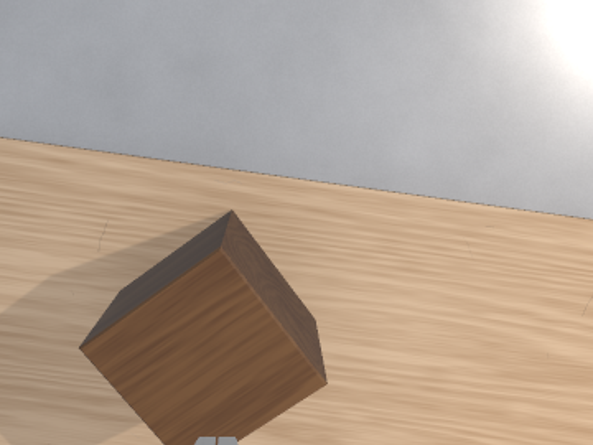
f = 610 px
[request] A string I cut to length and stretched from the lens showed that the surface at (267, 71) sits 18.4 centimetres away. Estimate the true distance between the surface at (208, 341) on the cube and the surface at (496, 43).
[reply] Straight line: 12 centimetres.
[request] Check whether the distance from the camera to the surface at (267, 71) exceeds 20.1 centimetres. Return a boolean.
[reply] false
